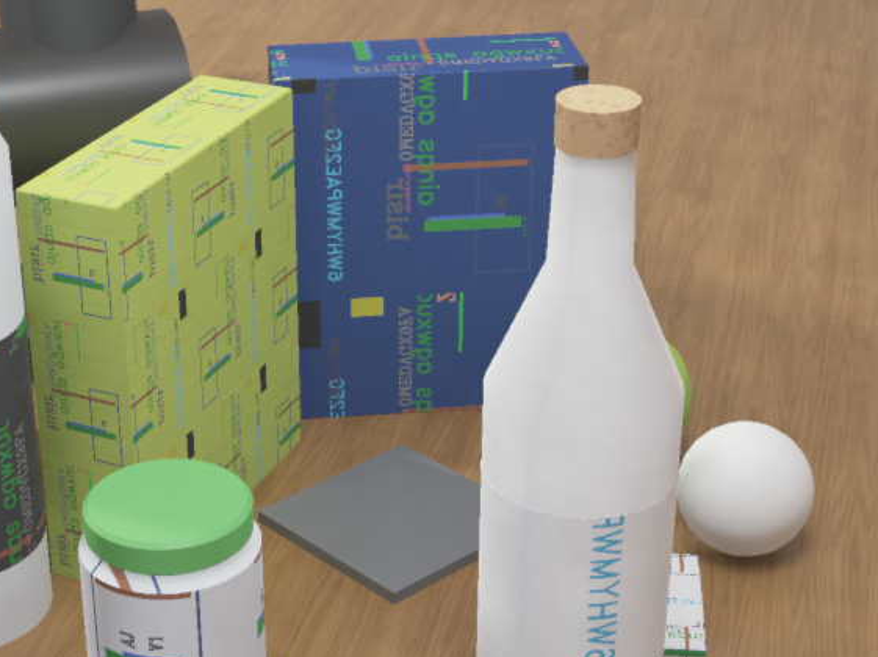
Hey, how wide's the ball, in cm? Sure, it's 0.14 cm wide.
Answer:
Roughly 6.5 cm. The 0.14 cm figure must have the wrong number or unit.
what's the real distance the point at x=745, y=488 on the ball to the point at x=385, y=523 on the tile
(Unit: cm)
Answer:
Roughly 18.2 cm.
